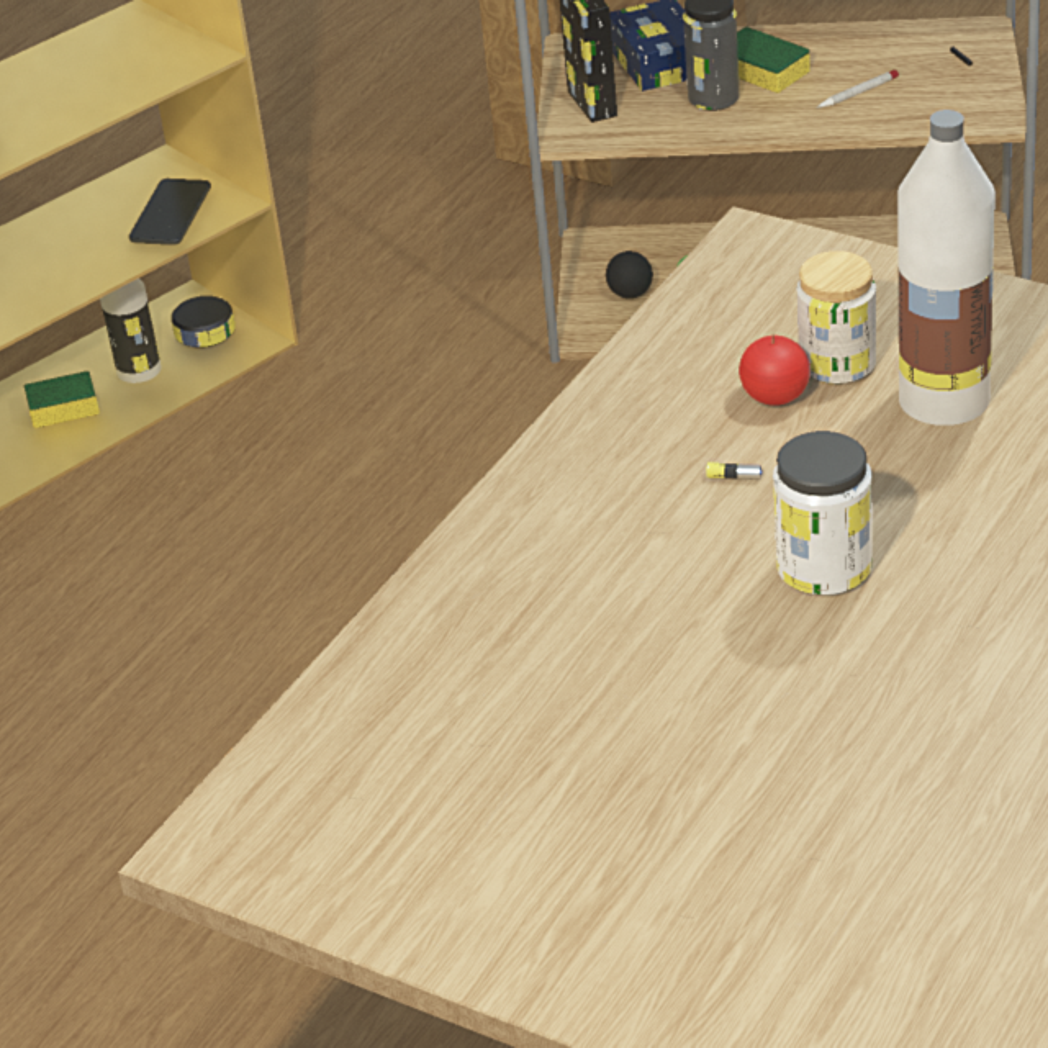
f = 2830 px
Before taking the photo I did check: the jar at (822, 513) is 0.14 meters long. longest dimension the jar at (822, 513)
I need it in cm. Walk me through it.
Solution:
Real size = 14.0 cm (as stated)
Answer: 14.0 cm
